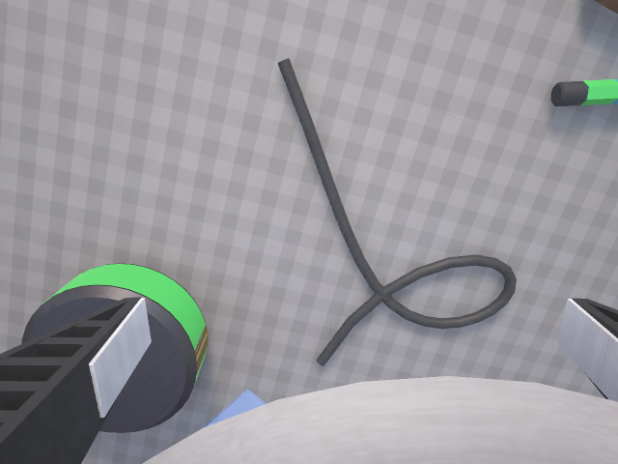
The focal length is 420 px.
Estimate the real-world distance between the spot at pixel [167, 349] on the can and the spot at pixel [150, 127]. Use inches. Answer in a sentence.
Measured point to point, the spot at pixel [167, 349] on the can and the spot at pixel [150, 127] are 4.2 inches apart.
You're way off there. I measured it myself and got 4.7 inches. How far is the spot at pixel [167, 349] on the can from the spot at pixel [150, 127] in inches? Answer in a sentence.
The vector from the spot at pixel [167, 349] on the can to the spot at pixel [150, 127] has a length of 4.7 inches.
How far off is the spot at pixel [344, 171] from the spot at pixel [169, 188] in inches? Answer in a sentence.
The spot at pixel [169, 188] and the spot at pixel [344, 171] are 3.9 inches apart.
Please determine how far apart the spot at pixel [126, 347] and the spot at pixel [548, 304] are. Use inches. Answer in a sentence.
Between the spot at pixel [126, 347] and the spot at pixel [548, 304], the distance is 9.9 inches.
